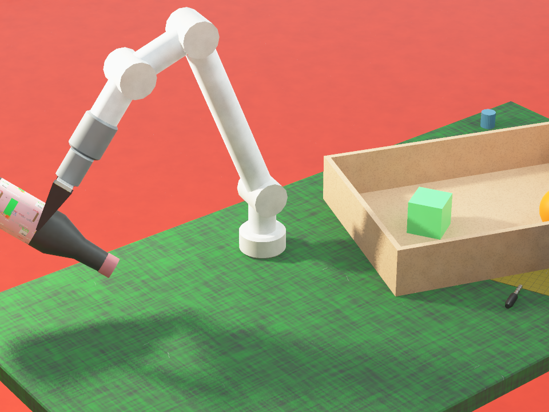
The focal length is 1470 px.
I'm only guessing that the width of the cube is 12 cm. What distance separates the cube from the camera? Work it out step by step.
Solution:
Physical span ≈ 7.0 cm
Edge pixels: (407, 209), (451, 217)
Span in pixels = √((451 - 407)² + (217 - 209)²) = 45 px
Depth = focal length × physical span / span in pixels = 1470 × 7.0 / 45 = 228.7 cm
